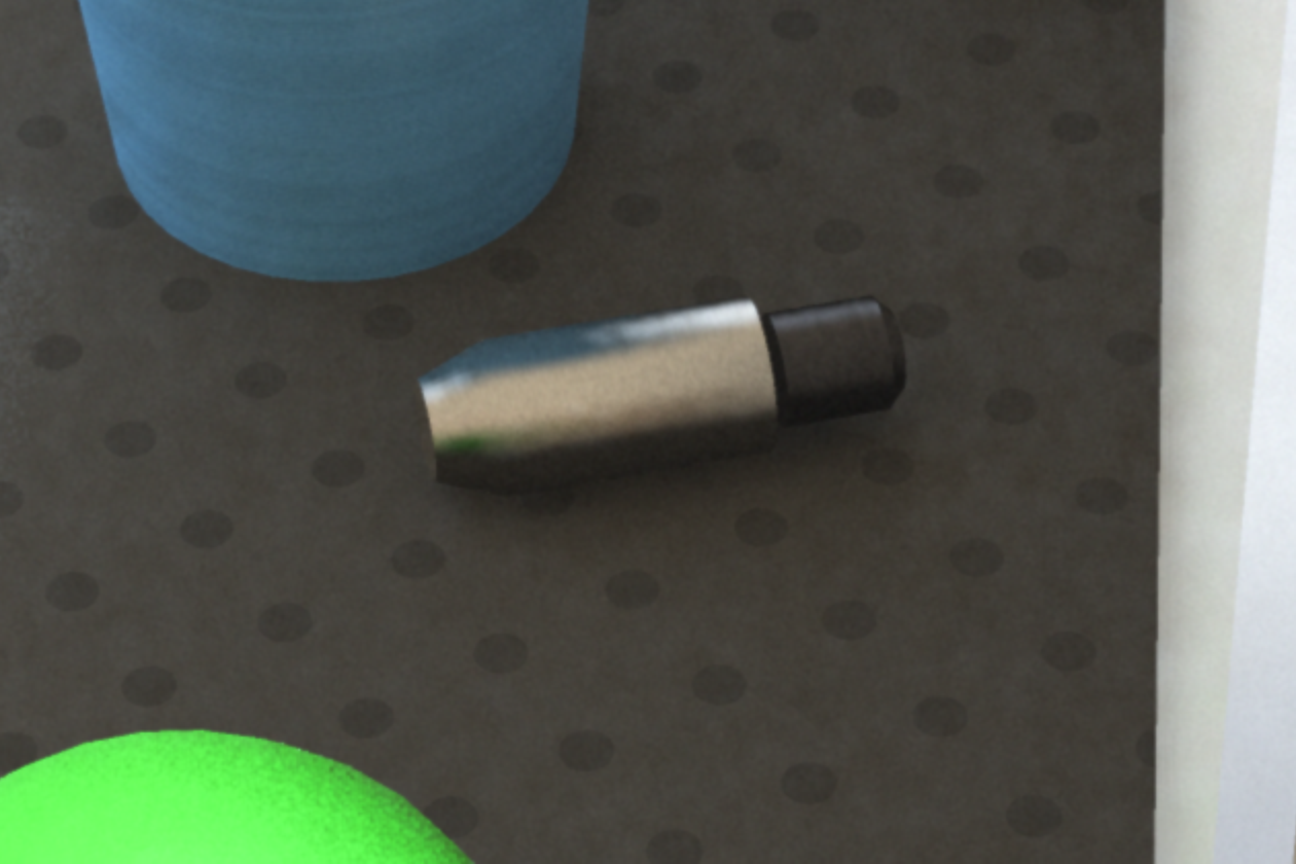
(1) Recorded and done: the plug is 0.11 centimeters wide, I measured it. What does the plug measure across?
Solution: That 0.11 centimeters doesn't fit this picture. I'd estimate 1.5 centimeters.
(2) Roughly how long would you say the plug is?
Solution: 4.8 centimeters.
